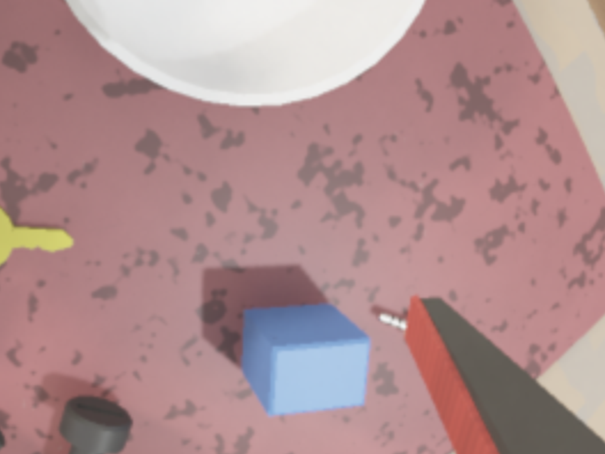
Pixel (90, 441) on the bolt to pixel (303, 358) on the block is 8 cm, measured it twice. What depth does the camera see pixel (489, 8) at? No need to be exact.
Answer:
28 cm.
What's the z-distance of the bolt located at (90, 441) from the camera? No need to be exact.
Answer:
24 cm.
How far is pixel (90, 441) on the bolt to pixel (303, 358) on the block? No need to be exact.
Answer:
8 cm.
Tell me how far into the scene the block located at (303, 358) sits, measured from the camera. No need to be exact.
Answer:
24 cm.
